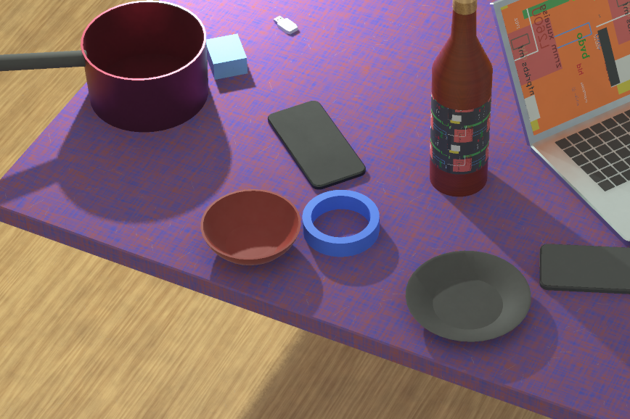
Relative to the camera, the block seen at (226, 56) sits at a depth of 2.78 m.
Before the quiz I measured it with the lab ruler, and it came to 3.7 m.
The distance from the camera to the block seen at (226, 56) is 3.7 m.
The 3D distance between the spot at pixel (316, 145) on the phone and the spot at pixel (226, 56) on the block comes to 0.27 m.
